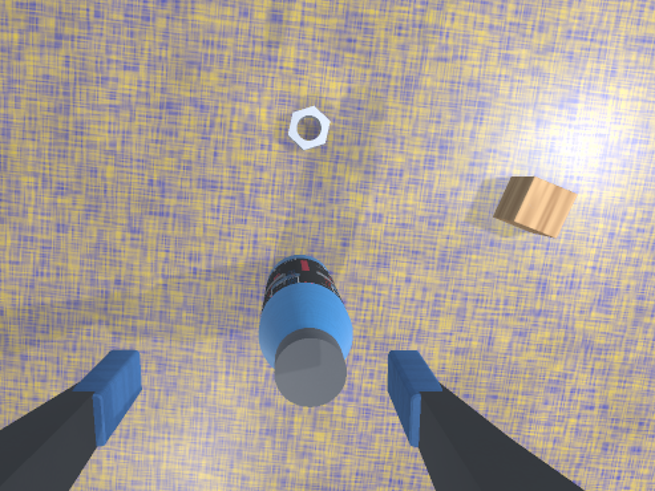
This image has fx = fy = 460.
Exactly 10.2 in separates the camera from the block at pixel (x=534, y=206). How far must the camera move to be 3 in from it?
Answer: 7.2 in
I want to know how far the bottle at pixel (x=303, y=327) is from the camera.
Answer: 6.7 in
